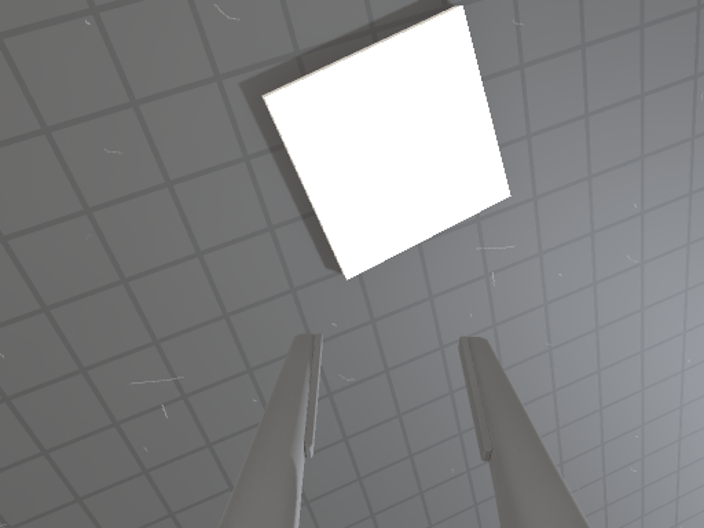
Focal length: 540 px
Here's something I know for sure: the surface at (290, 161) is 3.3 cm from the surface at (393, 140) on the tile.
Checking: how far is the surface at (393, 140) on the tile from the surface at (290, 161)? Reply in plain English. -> According to the information above, 3.3 cm.
